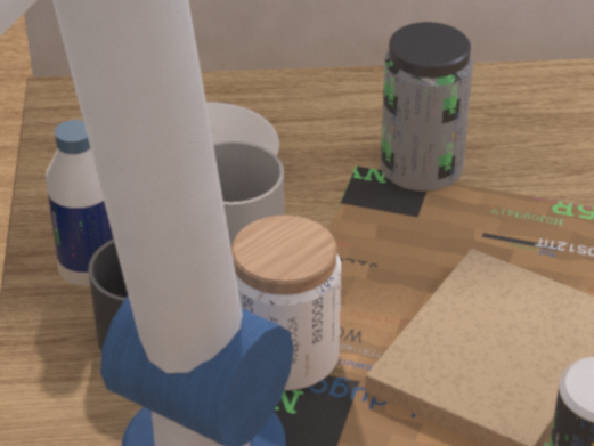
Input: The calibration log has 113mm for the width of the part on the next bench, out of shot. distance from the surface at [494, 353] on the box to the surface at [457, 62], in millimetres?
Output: I'd say 271mm.
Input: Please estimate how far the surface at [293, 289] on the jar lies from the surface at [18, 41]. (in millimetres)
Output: roughly 2222mm
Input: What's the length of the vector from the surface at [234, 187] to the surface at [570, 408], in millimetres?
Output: About 435mm.
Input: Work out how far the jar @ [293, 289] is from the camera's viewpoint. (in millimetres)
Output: It's about 1097mm away.
